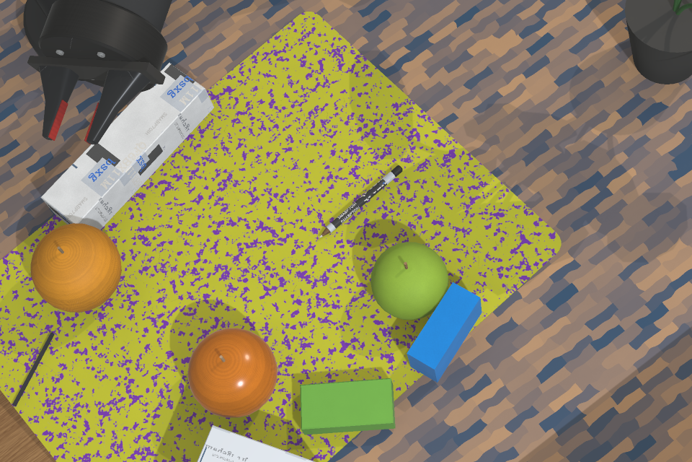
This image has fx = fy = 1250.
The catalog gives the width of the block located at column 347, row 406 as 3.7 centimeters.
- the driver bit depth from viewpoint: 99.2 centimeters.
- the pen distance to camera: 100.9 centimeters.
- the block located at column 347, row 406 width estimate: 3.7 centimeters.
